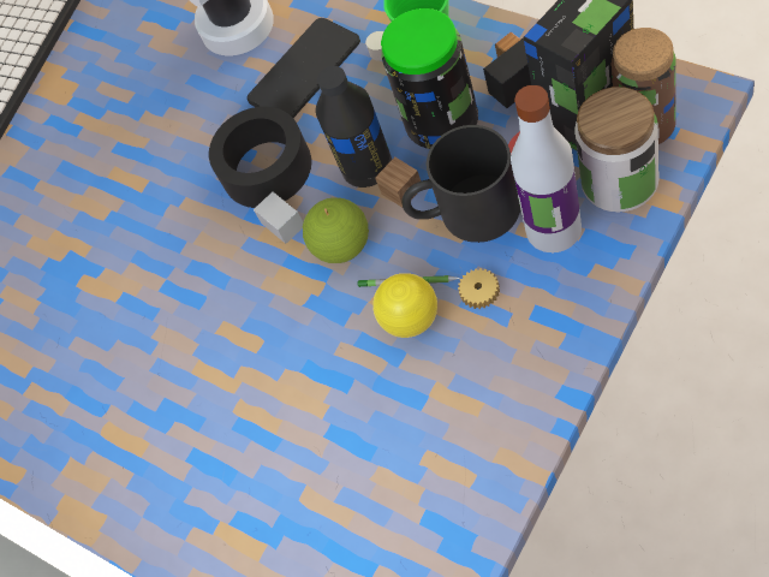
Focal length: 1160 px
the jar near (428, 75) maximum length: 14 centimeters
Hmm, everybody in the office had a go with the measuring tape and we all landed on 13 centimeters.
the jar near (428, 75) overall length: 13 centimeters
